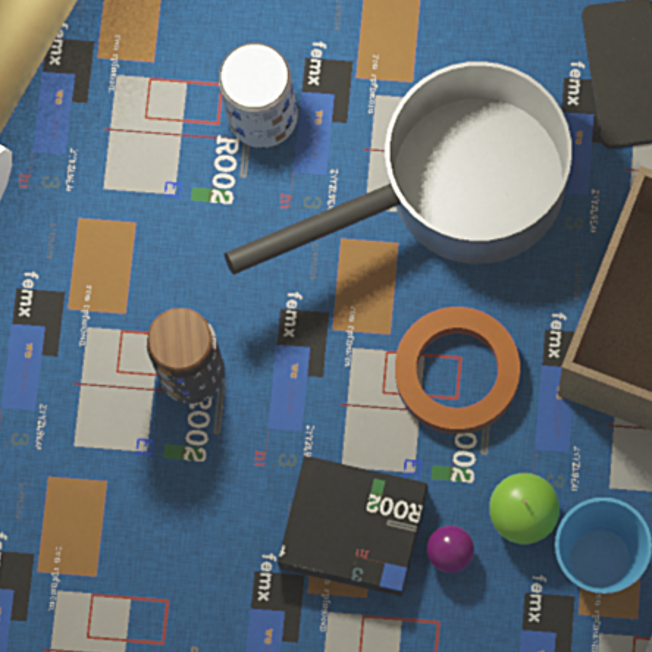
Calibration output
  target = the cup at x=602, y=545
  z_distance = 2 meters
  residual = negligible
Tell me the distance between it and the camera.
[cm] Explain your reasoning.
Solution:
Distance ≈ 200.0 cm (as stated)
No estimate is needed, so the answer is 200.0 cm.
